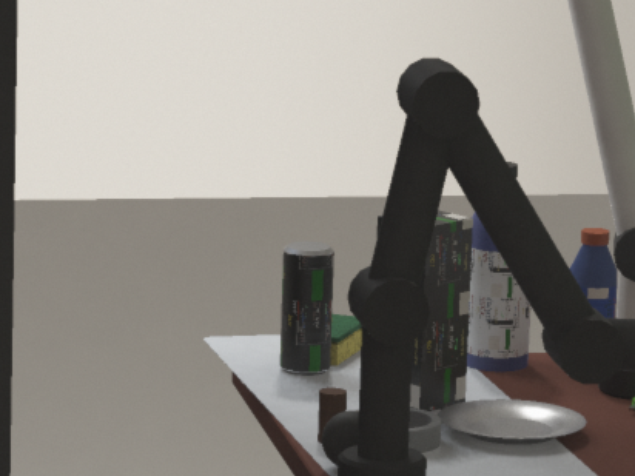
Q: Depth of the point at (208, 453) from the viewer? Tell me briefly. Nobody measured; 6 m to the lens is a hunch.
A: The depth is 7.17 m.
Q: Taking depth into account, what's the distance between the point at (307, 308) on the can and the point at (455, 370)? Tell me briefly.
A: approx 0.19 m
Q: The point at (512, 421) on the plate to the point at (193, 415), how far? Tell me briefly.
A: 2.96 m or so.
